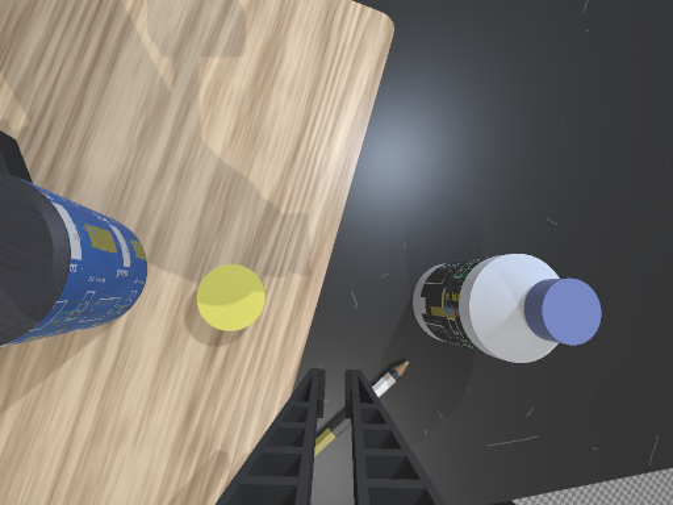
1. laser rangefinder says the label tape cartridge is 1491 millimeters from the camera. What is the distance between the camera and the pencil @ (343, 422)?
270 millimeters.
